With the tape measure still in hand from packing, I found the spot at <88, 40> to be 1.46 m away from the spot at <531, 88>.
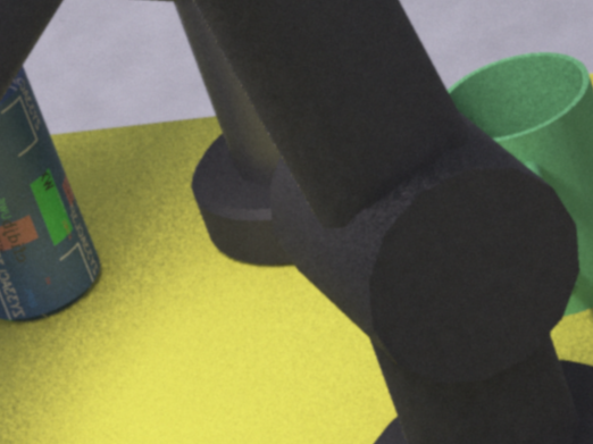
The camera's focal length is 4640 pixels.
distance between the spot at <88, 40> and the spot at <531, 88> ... 1.46 m
